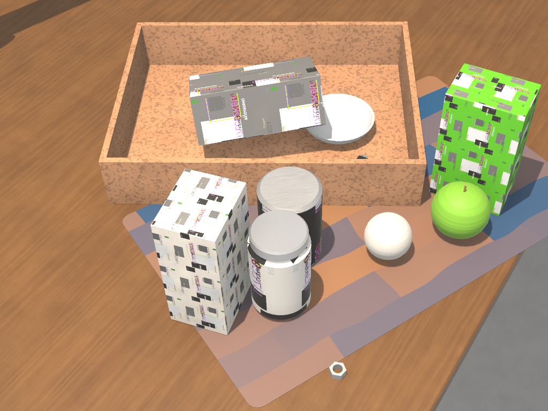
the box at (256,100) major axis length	16.7 centimeters
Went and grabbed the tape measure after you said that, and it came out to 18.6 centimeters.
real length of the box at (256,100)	18.6 centimeters
